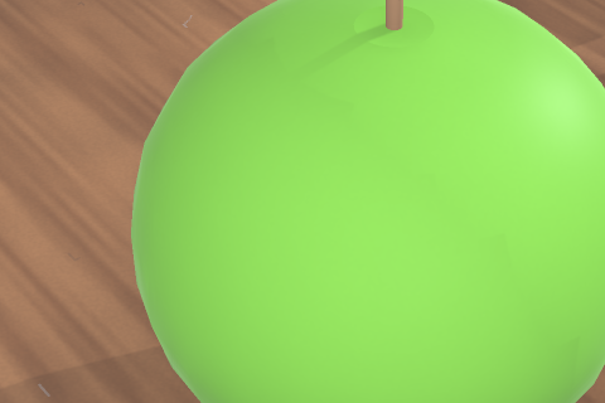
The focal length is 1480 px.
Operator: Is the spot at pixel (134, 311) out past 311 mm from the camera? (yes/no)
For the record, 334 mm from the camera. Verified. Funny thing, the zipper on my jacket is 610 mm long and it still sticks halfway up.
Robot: Yes.
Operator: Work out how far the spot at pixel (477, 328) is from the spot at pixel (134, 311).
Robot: 115 mm.
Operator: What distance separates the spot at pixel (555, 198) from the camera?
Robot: 244 mm.
